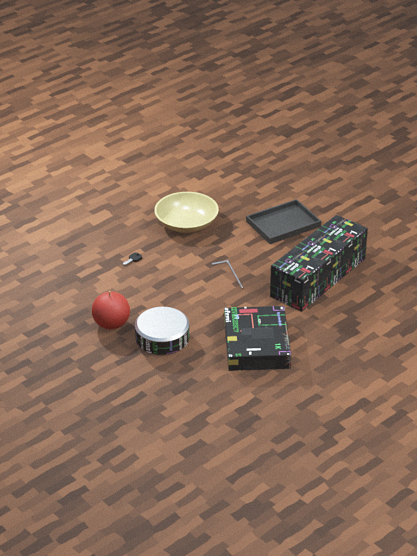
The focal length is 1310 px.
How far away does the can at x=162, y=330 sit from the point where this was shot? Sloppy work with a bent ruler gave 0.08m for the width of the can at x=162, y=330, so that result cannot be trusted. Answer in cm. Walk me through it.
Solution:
Real size ≈ 8.3 cm
Edge pixels: (135, 330), (189, 330)
Size in the image = 189 - 135 = 54 px
Distance = focal length × real size / size in the image = 1310 × 8.3 / 54 = 201.4 cm
